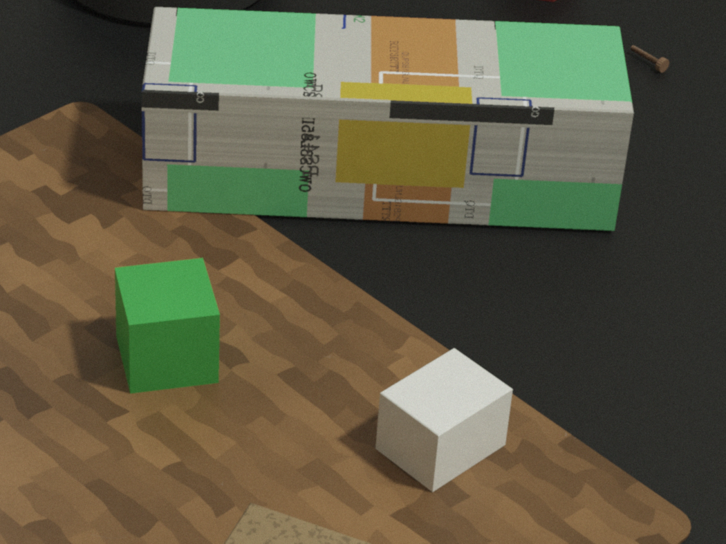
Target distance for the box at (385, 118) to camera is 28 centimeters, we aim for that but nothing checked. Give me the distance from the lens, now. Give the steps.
True span ≈ 21.4 cm
Opposite edges: (141, 107), (631, 129)
Span in the image = √((631 − 141)² + (129 − 107)²) = 490 px
Focal length ≈ 2150 px
Distance from the camera = focal length × true span ÷ span in the image = 2150 × 21.4 ÷ 490 = 93.9 cm
